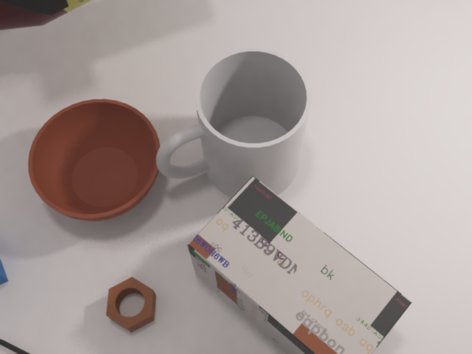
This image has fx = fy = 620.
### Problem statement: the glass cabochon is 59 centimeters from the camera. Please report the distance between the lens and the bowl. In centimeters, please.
50.3 centimeters.

